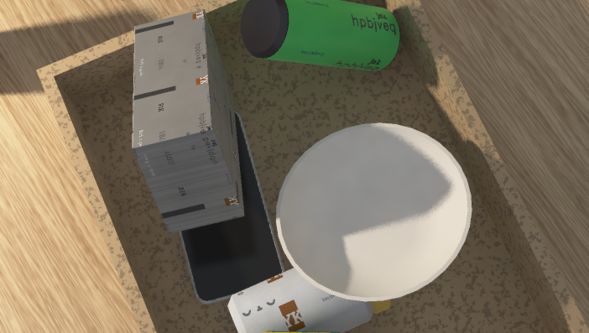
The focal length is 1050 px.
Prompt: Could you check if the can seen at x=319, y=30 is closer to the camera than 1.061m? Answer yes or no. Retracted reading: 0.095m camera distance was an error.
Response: Yes.

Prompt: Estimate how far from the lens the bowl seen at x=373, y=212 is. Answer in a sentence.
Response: That's 0.808m.

